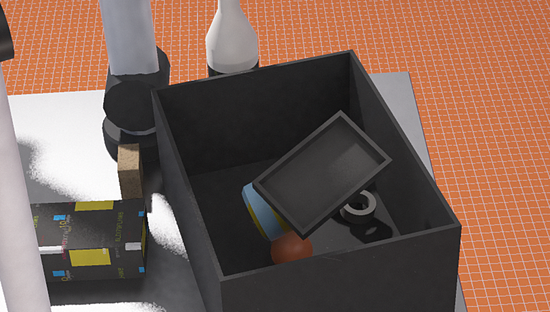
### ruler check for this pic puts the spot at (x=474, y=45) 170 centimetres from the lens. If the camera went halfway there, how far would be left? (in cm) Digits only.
85

